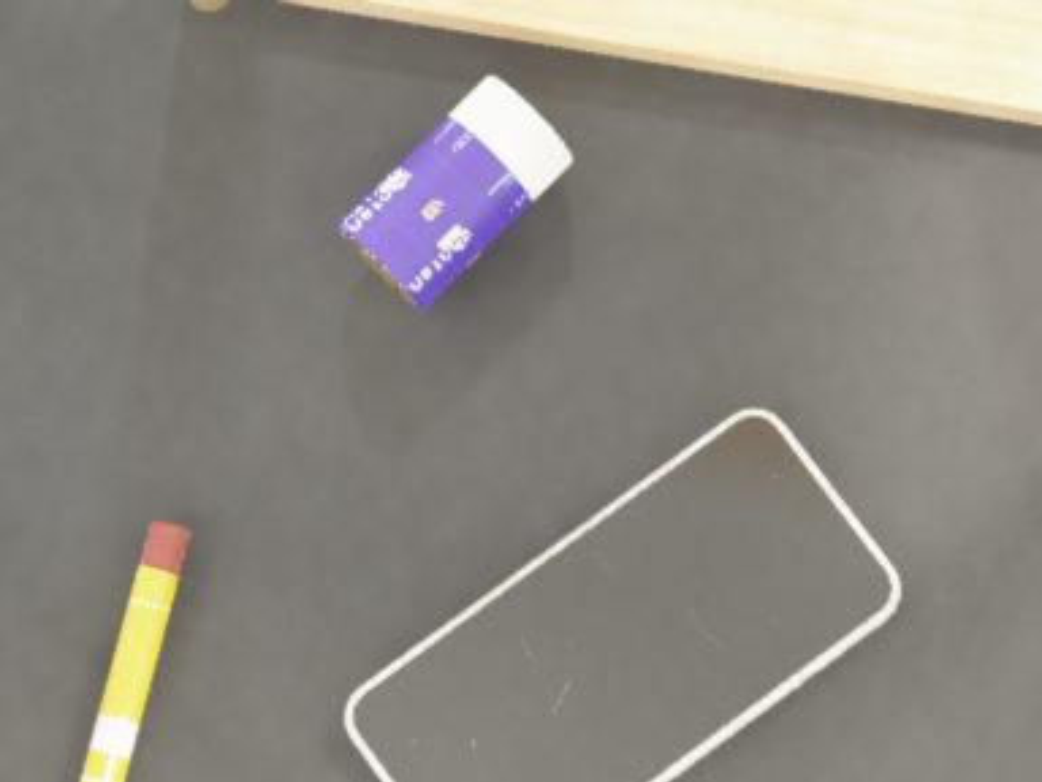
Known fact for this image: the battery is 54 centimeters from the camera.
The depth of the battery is 54 centimeters.
